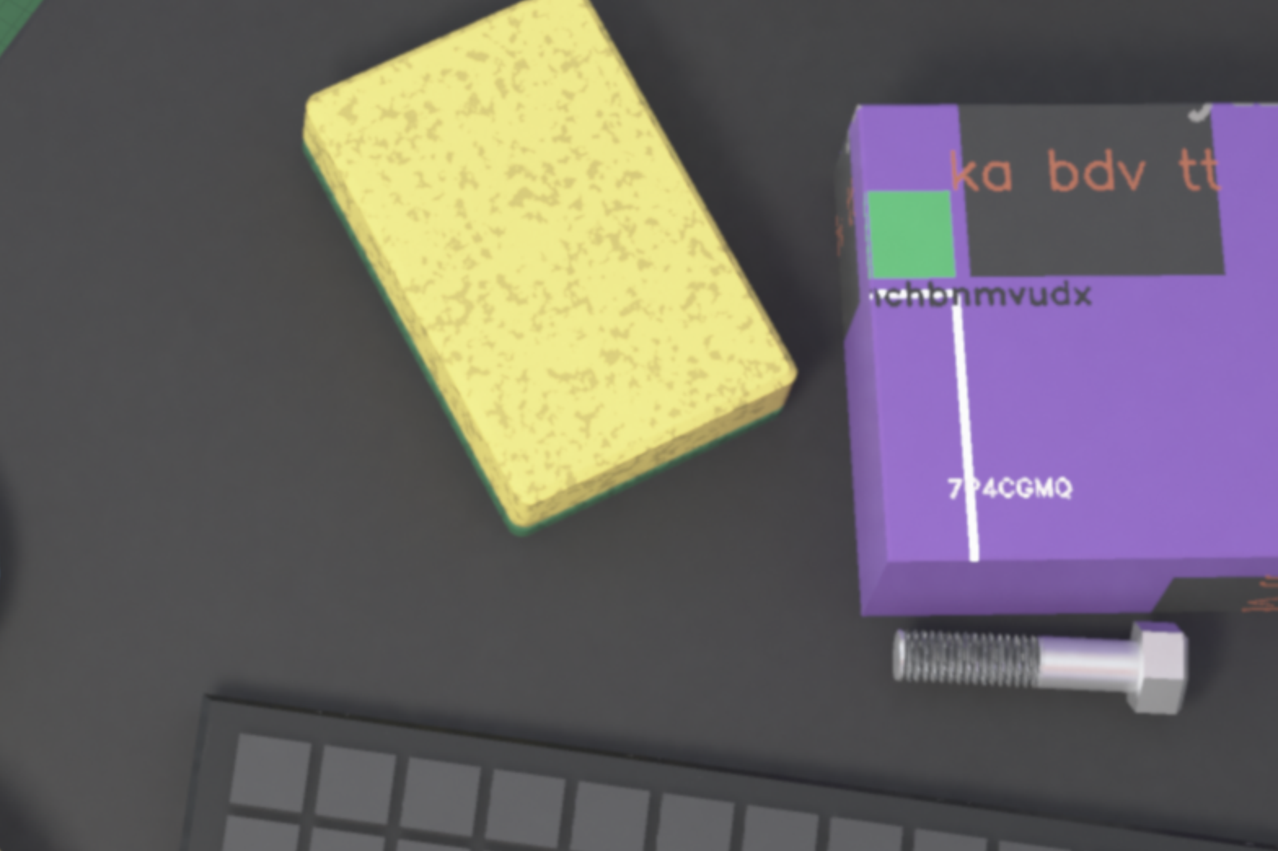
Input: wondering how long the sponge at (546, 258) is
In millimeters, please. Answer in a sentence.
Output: That's around 113 mm.
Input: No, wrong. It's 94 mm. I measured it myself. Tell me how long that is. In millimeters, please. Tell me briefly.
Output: 94 mm.
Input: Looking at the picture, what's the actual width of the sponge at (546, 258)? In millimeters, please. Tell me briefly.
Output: 62 mm wide.
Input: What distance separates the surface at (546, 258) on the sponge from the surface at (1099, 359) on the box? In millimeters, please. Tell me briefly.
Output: 106 mm
